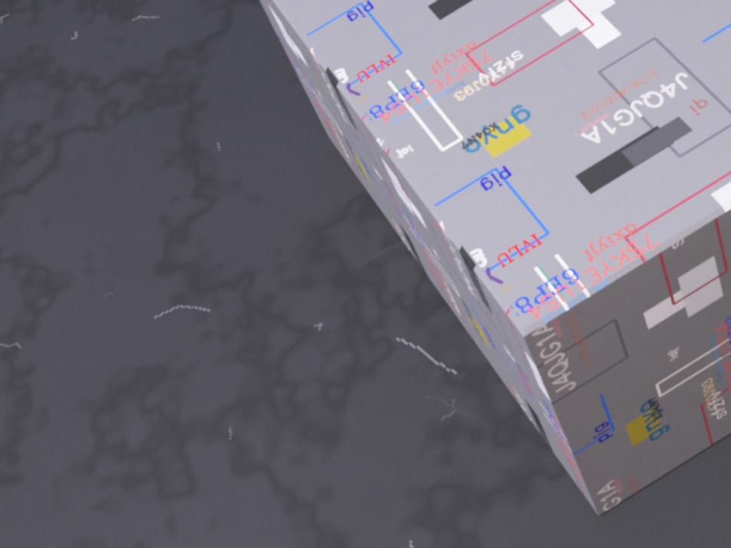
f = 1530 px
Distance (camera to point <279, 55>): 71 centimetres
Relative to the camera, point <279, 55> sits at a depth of 71 centimetres.
